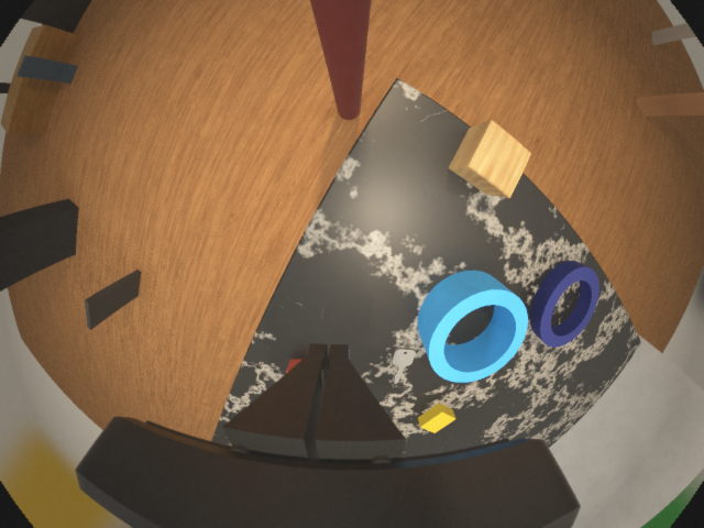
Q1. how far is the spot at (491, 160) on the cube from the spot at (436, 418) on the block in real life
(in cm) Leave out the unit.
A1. 30.7

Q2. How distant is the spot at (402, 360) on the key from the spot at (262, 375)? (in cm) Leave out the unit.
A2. 16.9

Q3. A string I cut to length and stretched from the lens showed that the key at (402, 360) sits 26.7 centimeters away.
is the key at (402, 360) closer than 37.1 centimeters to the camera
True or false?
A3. true

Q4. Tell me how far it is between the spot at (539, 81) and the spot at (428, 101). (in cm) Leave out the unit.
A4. 128.4

